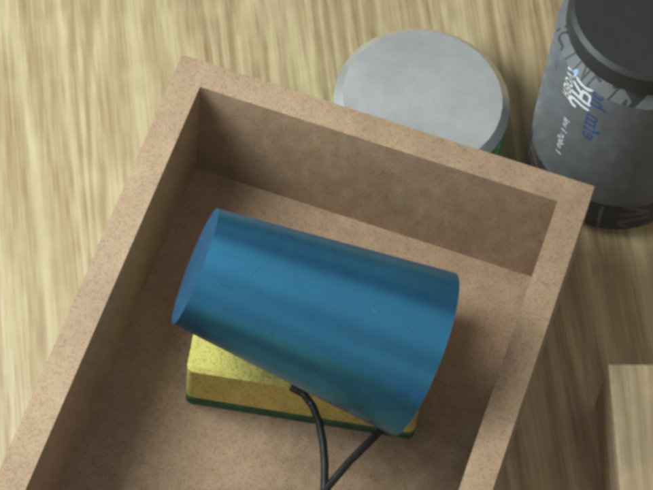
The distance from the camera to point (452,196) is 51 inches.
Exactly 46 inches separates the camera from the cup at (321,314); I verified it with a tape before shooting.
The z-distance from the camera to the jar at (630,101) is 49 inches.
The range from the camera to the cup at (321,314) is 46 inches.
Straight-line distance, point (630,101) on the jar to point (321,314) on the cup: 7 inches.
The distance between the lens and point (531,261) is 51 inches.
